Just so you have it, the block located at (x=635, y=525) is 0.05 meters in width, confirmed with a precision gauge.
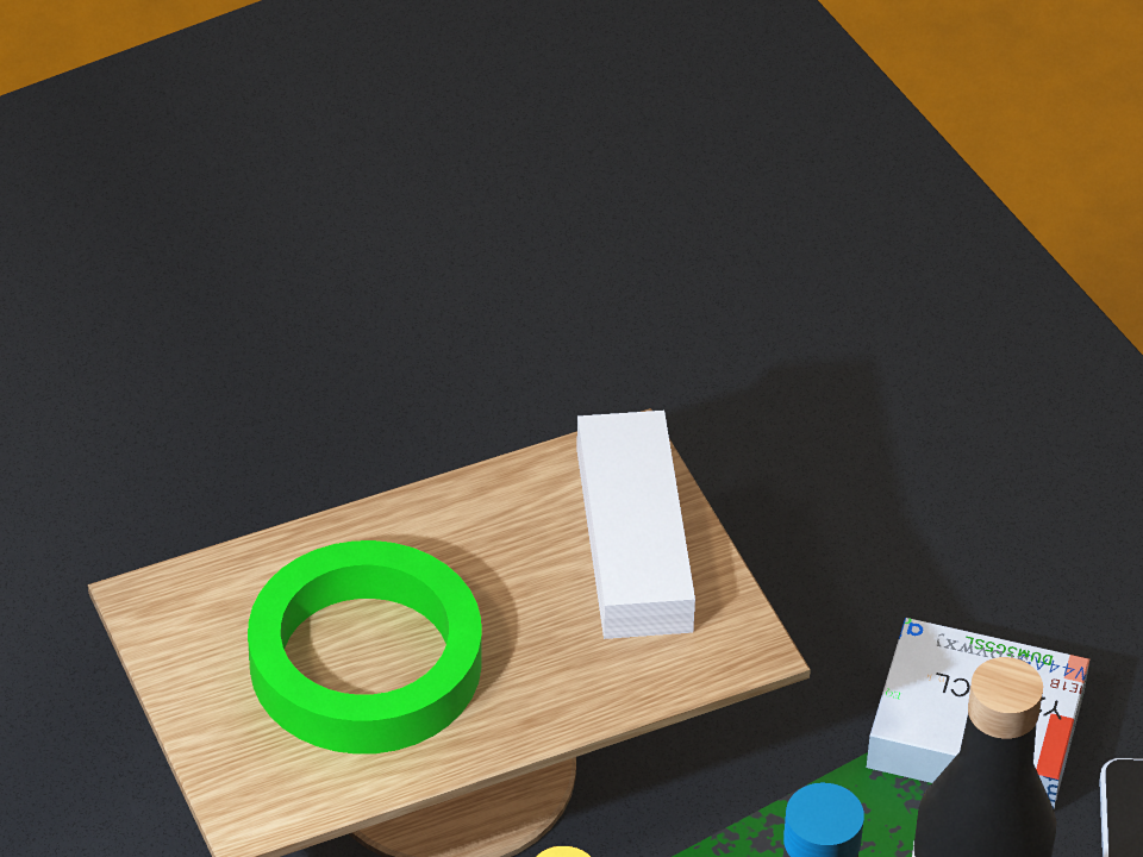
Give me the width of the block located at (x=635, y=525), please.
Based on your figure, 0.05 meters.
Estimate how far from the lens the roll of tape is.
Depth: 2.11 meters.
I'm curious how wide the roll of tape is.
0.12 meters
